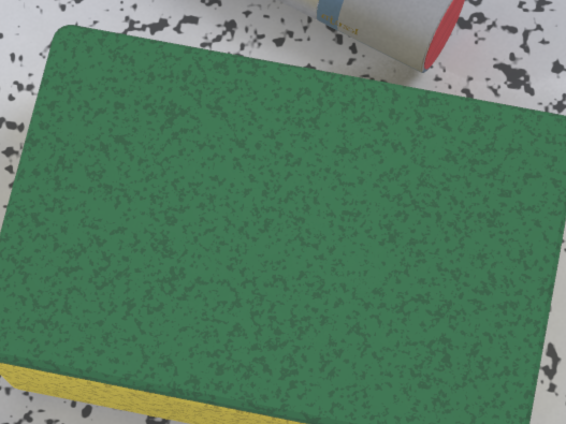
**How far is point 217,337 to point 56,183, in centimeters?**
4.5

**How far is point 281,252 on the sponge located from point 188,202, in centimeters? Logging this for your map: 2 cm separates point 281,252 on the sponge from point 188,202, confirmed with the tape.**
2

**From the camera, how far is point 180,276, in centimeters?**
30.6

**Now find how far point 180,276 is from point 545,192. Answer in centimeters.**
6.9

